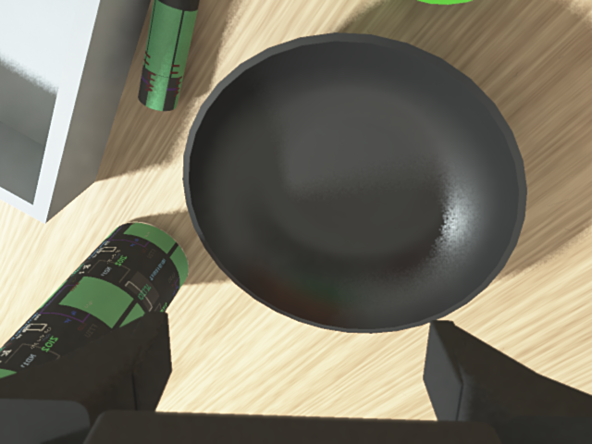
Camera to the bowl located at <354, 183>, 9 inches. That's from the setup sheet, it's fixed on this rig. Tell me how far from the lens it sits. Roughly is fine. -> 9 inches.
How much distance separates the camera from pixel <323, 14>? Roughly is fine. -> 8 inches.
